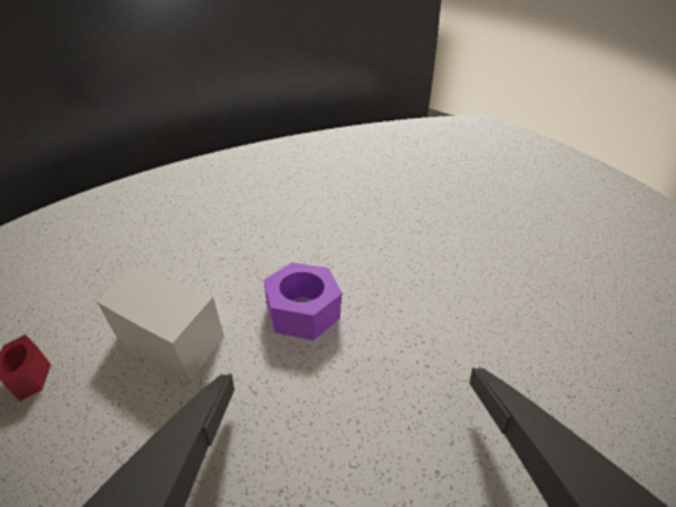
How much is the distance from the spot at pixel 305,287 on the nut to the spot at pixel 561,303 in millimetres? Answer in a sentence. A straight line from the spot at pixel 305,287 on the nut to the spot at pixel 561,303 would be 183mm long.
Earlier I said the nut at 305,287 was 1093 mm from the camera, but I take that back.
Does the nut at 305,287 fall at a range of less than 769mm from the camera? yes
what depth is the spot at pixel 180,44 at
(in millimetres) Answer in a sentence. The spot at pixel 180,44 has a depth from the camera of 451mm.
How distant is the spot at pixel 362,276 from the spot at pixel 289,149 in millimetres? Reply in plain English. Straight-line distance, the spot at pixel 289,149 to the spot at pixel 362,276: 262mm.
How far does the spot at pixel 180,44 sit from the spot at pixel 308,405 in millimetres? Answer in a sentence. The segment joining the spot at pixel 308,405 and the spot at pixel 180,44 has a length of 591mm.
